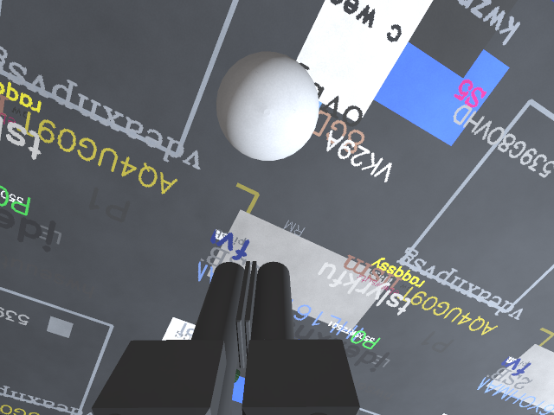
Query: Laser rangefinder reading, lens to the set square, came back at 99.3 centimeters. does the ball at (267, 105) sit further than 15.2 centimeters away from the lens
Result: no
